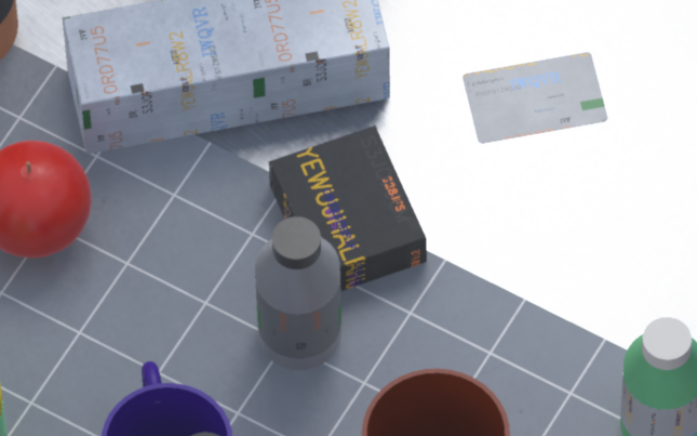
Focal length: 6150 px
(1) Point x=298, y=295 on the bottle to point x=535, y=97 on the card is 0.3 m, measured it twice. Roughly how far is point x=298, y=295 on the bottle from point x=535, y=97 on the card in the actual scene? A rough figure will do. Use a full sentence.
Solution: The segment joining point x=298, y=295 on the bottle and point x=535, y=97 on the card has a length of 0.3 m.
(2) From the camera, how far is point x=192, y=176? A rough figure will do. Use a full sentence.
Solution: Point x=192, y=176 has a depth from the camera of 4.5 m.
